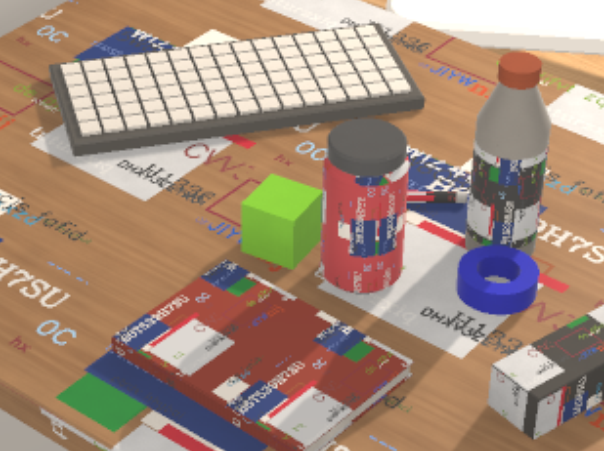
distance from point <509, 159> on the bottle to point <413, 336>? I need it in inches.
5.7 inches
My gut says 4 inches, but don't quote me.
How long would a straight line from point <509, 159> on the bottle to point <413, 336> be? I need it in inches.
5.7 inches
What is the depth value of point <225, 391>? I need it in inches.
45.3 inches
